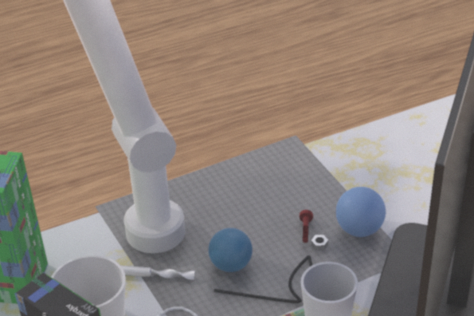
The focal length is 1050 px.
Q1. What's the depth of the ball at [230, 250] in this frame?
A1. Approx. 1.32 m.

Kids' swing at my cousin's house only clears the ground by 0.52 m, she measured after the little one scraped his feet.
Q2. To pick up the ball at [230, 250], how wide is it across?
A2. Approx. 0.06 m.

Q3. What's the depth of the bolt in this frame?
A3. Approx. 1.41 m.

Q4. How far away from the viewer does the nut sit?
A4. Approx. 1.39 m.

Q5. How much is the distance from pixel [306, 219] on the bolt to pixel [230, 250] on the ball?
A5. Approx. 0.14 m.

